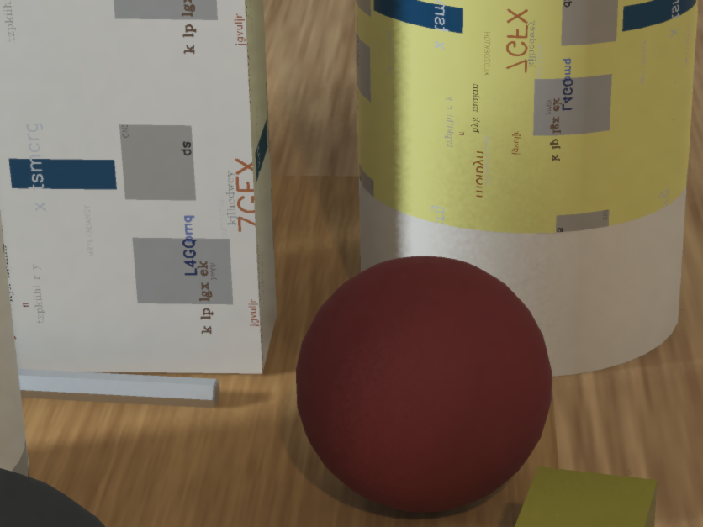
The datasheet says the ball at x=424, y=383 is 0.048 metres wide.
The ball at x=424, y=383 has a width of 0.048 metres.
